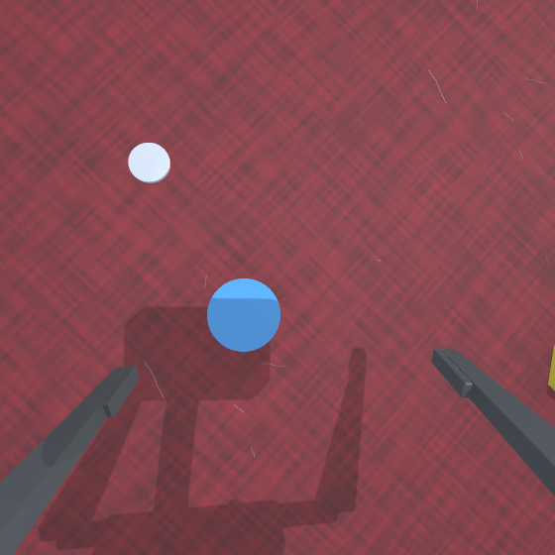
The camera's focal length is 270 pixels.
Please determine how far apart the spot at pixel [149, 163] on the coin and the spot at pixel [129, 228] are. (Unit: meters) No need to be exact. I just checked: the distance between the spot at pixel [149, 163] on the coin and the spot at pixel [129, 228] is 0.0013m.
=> 0.0013m can't be right. It looks like about 0.04m.
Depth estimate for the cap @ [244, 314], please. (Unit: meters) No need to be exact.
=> 0.11m
